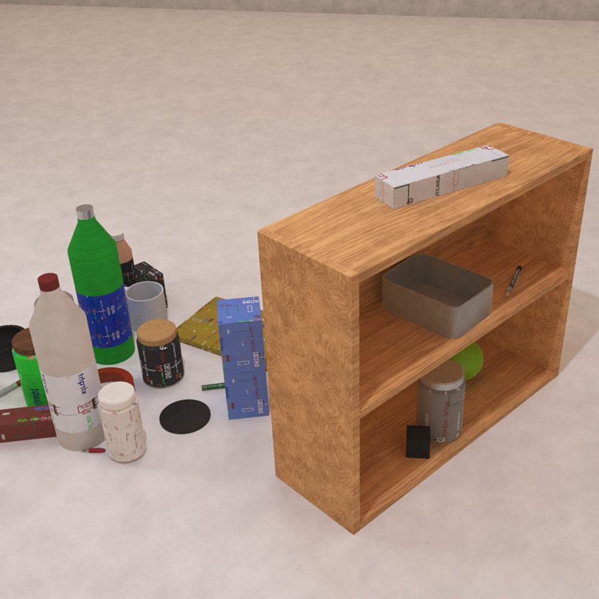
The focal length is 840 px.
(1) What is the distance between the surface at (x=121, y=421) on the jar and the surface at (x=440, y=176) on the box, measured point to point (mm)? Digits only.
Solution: 621
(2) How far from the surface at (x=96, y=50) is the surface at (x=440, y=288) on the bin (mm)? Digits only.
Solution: 2575
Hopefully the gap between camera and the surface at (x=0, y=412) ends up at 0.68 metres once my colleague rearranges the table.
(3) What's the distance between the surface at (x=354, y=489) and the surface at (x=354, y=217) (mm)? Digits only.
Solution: 381
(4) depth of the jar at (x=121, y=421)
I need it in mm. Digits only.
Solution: 1326
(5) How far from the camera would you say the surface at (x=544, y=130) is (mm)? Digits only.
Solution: 2529
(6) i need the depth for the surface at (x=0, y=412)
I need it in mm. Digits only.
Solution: 1438
